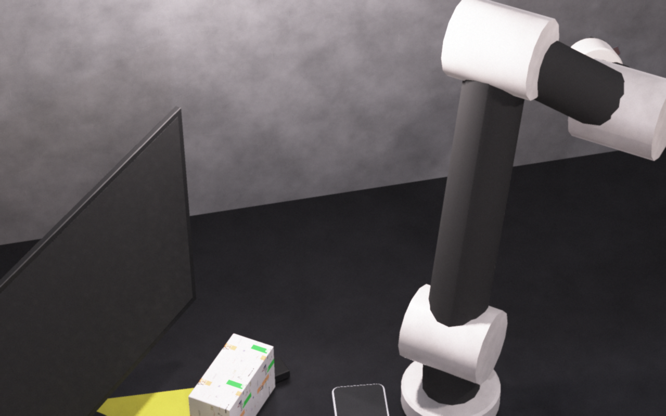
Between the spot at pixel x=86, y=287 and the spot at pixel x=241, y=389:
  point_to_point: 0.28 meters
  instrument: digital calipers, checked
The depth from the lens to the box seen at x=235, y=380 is 2.28 meters.
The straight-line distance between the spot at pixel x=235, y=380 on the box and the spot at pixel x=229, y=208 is 0.41 meters.
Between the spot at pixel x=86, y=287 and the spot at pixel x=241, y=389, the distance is 0.28 meters.
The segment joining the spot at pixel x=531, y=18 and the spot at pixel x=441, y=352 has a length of 0.43 meters.
